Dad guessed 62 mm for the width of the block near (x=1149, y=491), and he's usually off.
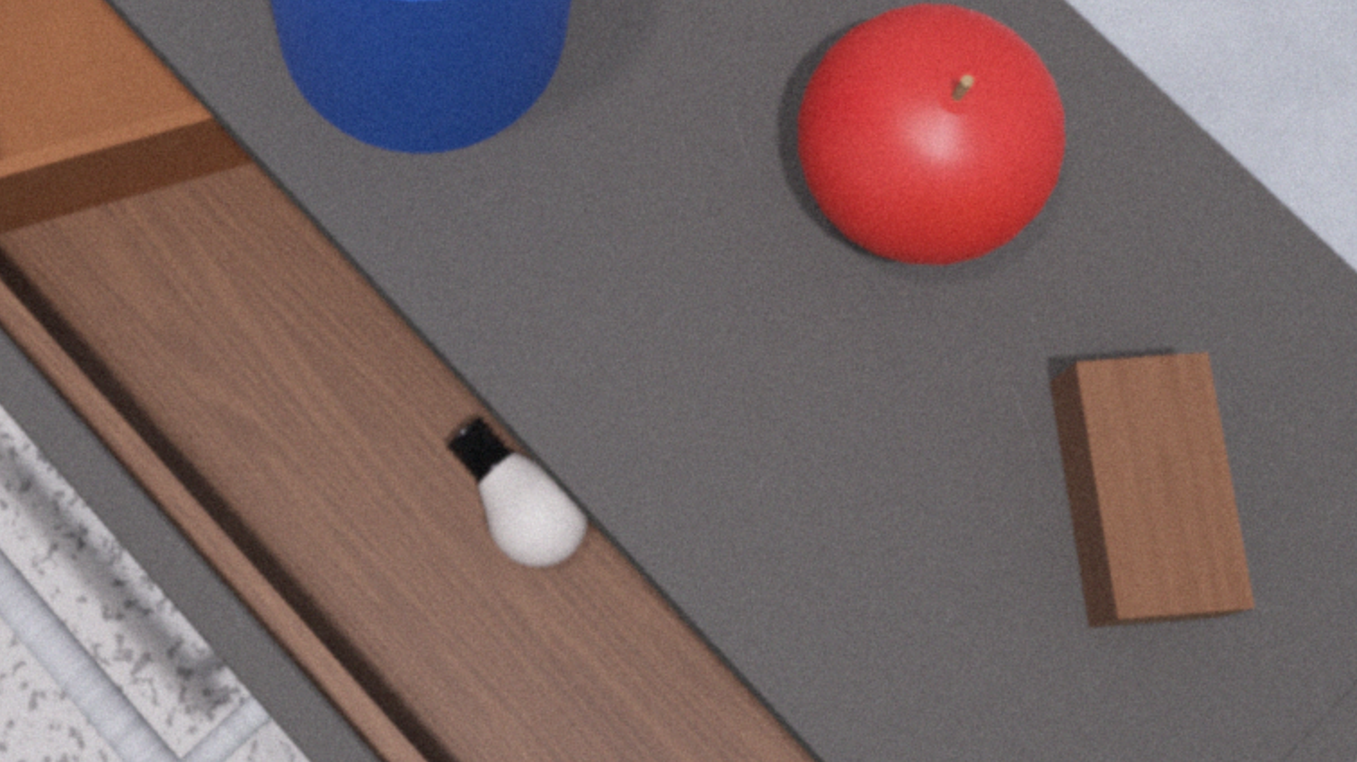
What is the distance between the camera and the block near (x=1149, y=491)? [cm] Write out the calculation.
Real size ≈ 3.5 cm
Opposite edges: (1070, 502), (1230, 476)
Size in pixels = √((1230 - 1070)² + (502 - 476)²) = 162 px
Focal length ≈ 2160 px
Depth = focal length × real size / size in pixels = 2160 × 3.5 / 162 = 46.7 cm
